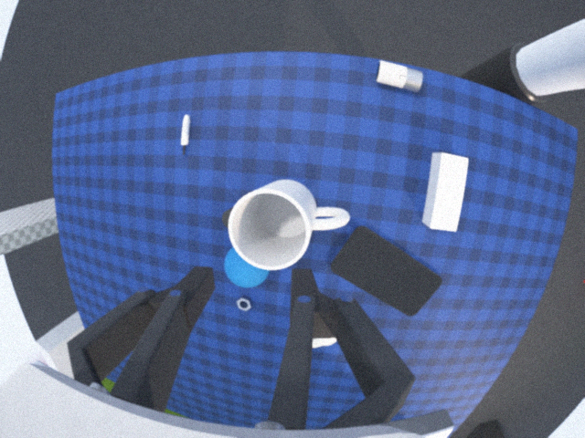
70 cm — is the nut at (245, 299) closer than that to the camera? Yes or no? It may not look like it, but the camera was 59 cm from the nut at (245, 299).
Yes.
